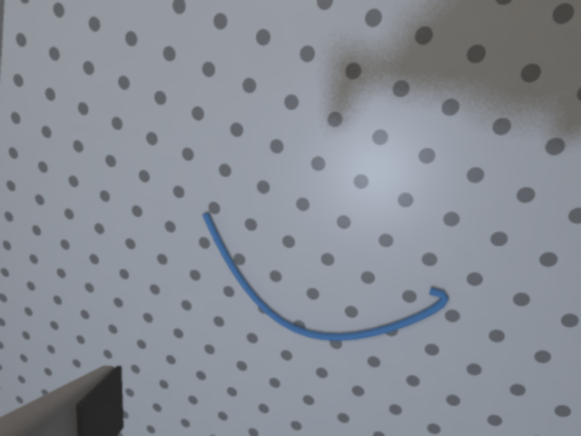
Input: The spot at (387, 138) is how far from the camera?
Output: Estimated at 27 centimeters.
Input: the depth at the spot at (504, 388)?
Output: Roughly 30 centimeters from the viewpoint.
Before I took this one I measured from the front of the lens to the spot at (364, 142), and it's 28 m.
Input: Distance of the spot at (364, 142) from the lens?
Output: I think there's been a mix-up: it looks like 28 centimeters, not 28 m.
